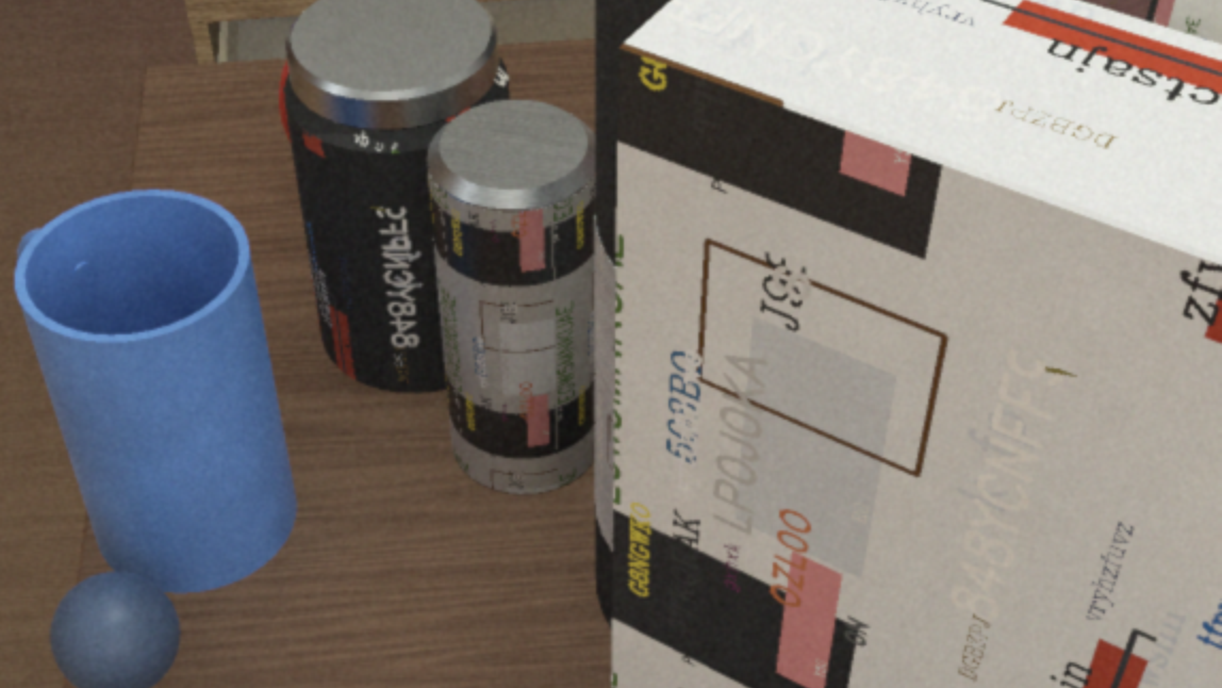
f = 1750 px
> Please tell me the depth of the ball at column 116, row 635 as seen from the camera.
Around 0.529 metres.
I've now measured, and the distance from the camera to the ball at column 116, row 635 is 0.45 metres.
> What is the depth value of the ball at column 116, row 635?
That's given as 0.45 metres.
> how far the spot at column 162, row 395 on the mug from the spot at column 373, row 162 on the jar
Straight line: 0.09 metres.
